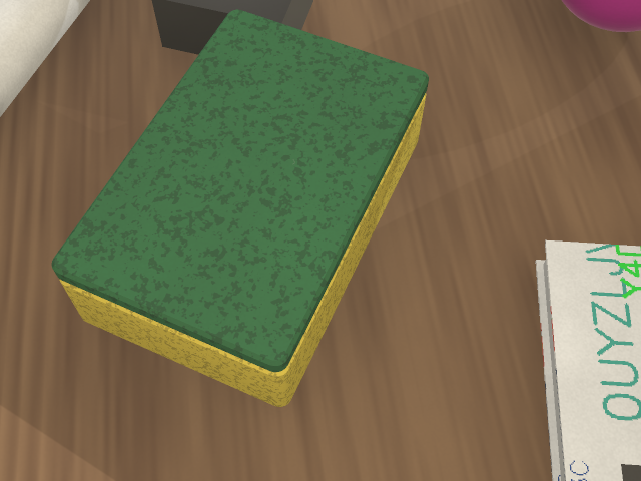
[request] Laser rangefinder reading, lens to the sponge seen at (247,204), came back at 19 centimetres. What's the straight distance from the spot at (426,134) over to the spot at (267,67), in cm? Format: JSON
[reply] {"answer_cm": 5.4}
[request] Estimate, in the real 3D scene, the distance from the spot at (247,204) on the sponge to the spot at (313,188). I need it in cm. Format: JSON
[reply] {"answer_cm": 1.6}
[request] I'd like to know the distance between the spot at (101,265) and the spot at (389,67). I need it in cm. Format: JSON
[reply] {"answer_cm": 9}
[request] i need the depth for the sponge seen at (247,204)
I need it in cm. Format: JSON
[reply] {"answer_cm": 19}
